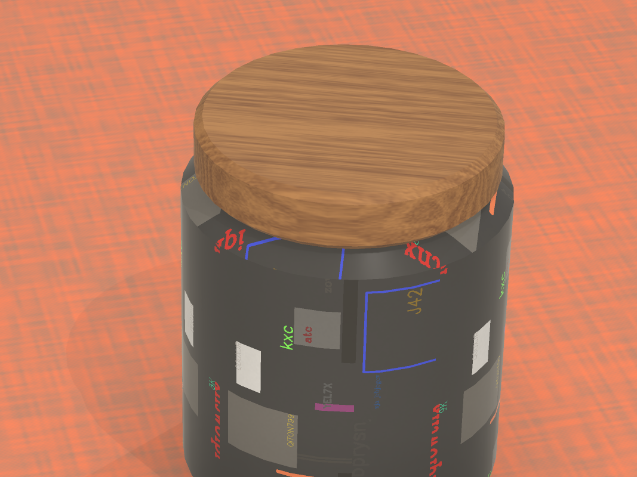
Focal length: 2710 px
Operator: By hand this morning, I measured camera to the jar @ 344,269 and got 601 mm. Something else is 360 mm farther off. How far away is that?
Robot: 961 mm
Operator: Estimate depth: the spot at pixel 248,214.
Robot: 604 mm
